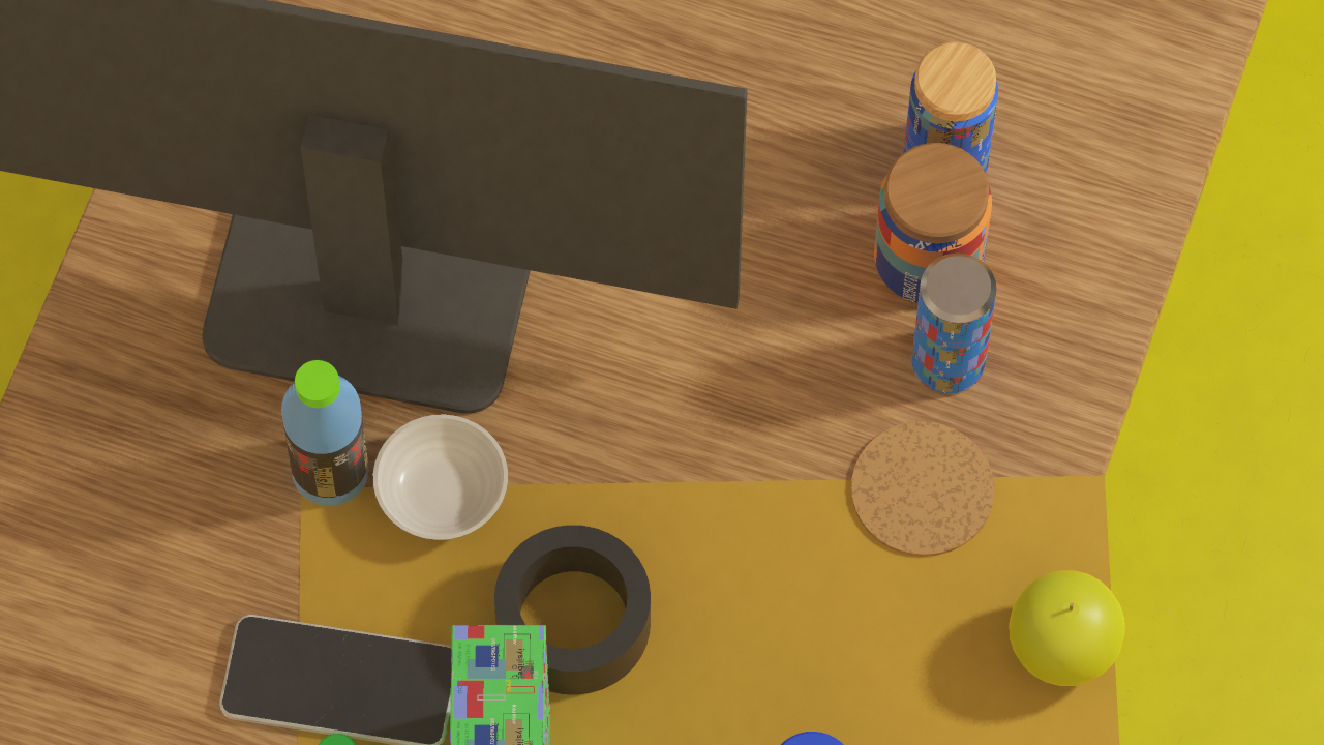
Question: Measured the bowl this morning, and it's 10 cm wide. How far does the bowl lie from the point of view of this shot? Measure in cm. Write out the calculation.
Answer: True size ≈ 10.0 cm, as given
Edges: (373, 477), (507, 477)
Apparent size = 507 − 373 = 134 px
Focal length ≈ 5140 px
Distance from the camera = focal length × true size ÷ apparent size = 5140 × 10.0 ÷ 134 = 383.6 cm
